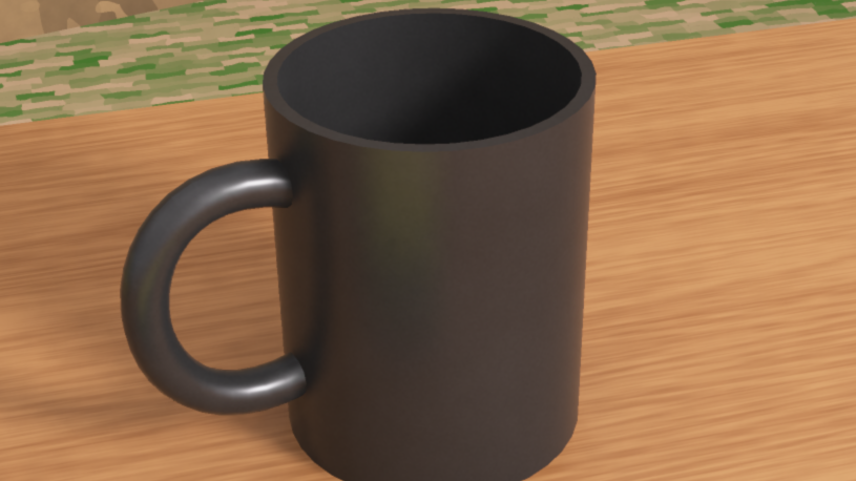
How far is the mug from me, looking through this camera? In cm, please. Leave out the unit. 28.9
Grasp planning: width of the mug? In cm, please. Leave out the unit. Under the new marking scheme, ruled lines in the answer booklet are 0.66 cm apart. 9.4
